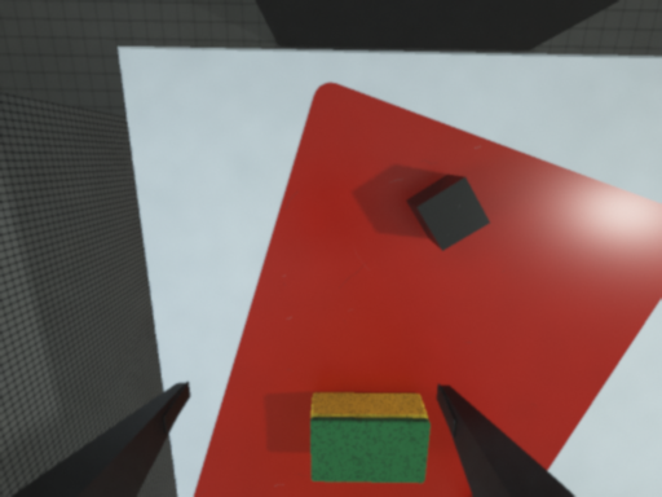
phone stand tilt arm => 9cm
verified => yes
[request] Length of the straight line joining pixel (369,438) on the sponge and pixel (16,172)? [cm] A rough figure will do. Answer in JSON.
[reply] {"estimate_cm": 61}
